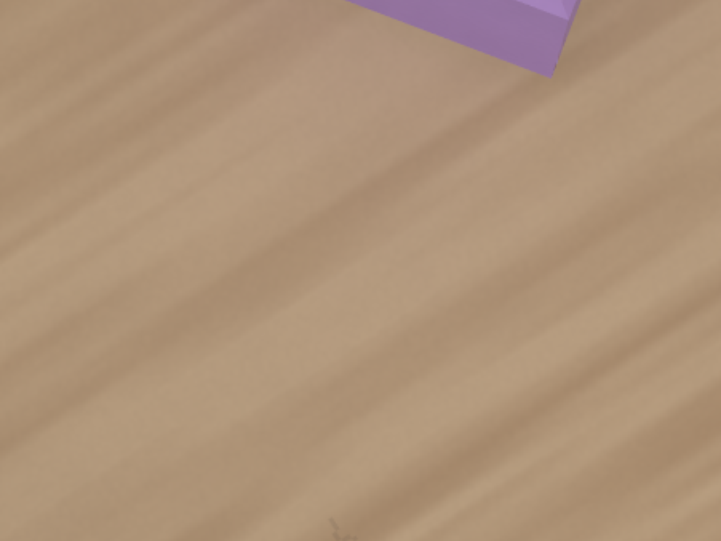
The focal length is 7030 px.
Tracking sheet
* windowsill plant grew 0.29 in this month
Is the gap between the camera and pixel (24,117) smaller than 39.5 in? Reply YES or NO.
YES.
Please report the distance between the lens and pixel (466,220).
About 26.7 in.
